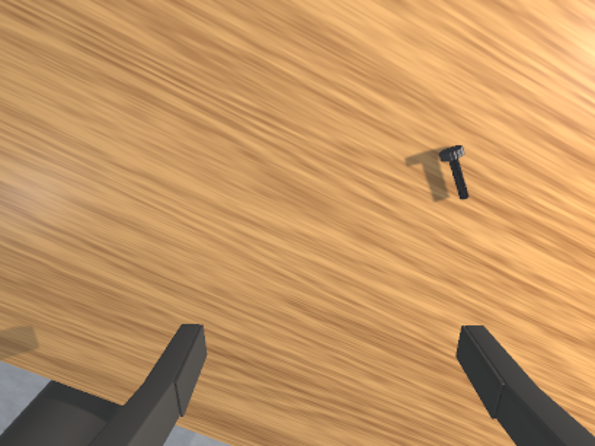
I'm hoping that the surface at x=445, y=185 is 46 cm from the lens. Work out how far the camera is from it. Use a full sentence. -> The surface at x=445, y=185 is at a depth of 23 cm.
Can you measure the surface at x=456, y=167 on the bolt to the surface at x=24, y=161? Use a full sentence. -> In the real scene, the surface at x=456, y=167 on the bolt and the surface at x=24, y=161 are separated by 28.6 cm, point to point.
